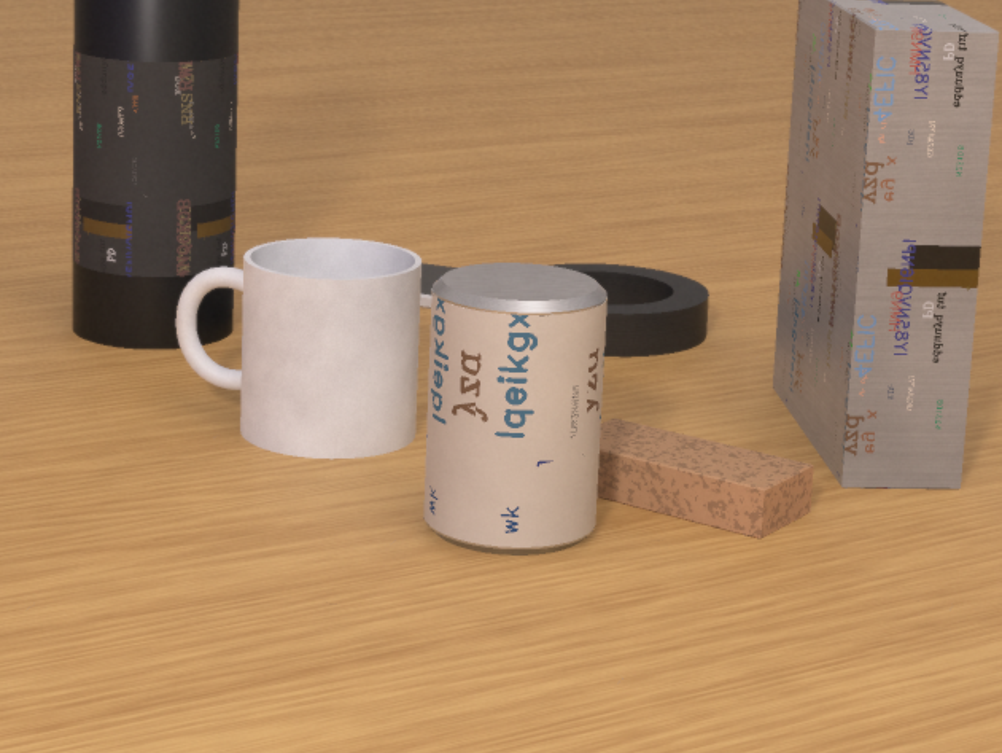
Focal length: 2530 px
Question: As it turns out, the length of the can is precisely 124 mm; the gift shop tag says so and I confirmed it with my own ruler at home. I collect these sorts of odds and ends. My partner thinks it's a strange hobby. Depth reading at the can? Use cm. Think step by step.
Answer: True span ≈ 12.4 cm (from the question)
Edge pixels: (510, 554), (520, 263)
Span in the image = √((520 − 510)² + (554 − 263)²) = 291 px
Depth = focal length × true span / span in the image = 2530 × 12.4 / 291 = 107.8 cm
